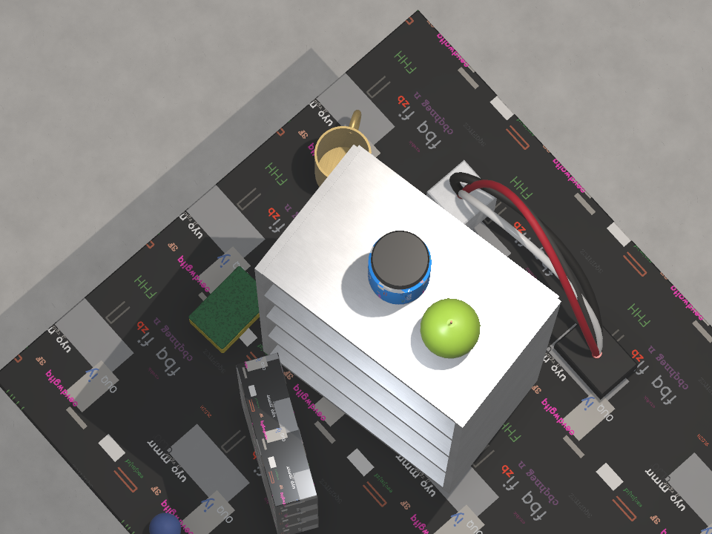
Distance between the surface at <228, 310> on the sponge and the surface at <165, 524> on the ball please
~0.3 m

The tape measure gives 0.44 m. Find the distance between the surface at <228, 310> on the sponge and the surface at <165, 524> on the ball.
0.44 m

